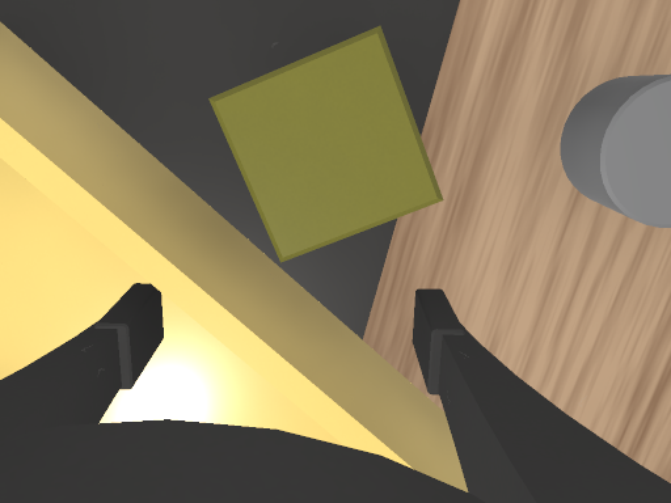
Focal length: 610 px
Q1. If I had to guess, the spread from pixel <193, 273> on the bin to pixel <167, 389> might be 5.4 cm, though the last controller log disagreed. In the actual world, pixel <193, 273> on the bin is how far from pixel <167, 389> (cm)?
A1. about 7.2 cm

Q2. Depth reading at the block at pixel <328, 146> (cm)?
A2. about 13.6 cm

